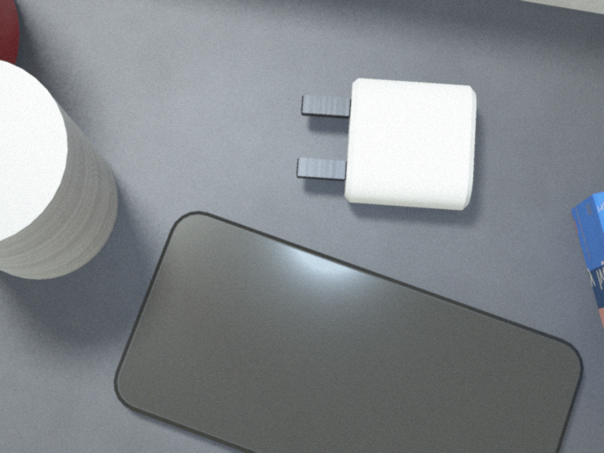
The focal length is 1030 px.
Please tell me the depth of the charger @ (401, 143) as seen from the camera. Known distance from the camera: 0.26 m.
0.26 m

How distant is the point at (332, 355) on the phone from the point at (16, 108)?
~0.099 m

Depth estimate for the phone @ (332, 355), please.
~0.261 m

